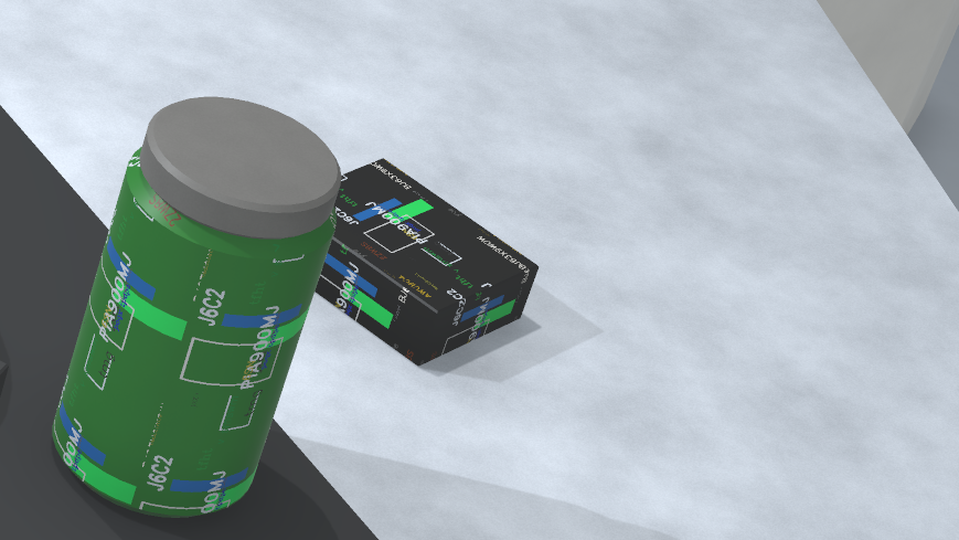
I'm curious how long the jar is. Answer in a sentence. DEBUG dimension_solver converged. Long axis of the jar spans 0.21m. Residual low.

The span of the jar along its longest direction is 0.21m.

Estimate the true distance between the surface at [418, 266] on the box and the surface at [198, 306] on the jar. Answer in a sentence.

From the surface at [418, 266] on the box to the surface at [198, 306] on the jar it is 0.29m.

